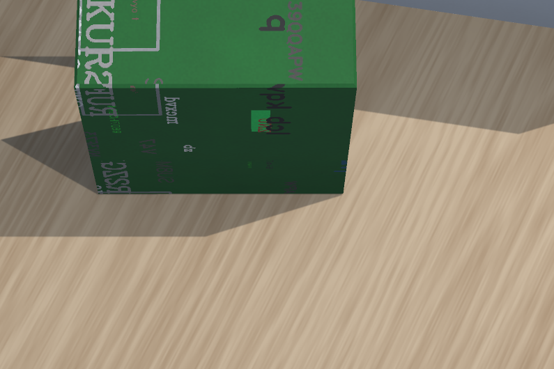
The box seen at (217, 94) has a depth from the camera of 47 centimeters.
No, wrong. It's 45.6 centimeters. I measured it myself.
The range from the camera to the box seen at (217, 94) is 45.6 centimeters.
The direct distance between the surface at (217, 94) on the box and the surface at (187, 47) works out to 1.4 centimeters.
